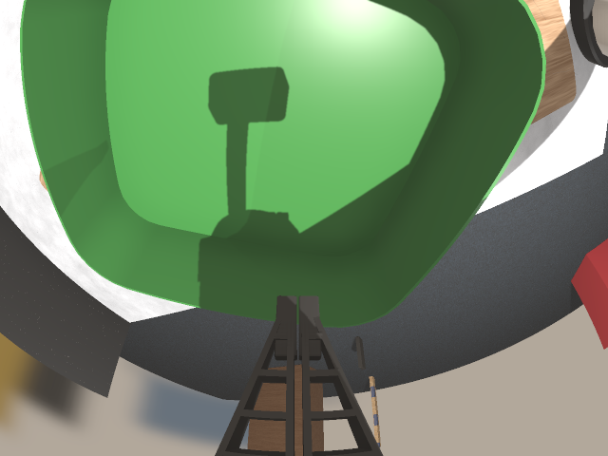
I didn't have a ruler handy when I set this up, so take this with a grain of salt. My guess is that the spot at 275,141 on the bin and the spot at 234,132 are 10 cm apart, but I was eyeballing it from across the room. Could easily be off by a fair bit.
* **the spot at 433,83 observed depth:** 14 cm
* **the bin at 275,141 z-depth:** 18 cm
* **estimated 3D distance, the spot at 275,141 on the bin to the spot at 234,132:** 3 cm
